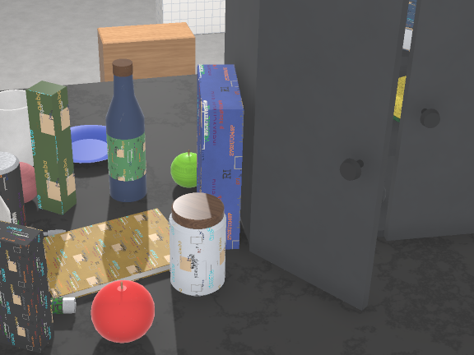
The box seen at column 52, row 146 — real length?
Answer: 21 centimeters
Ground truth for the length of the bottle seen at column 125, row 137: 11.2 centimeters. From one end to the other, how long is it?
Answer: 11.2 centimeters
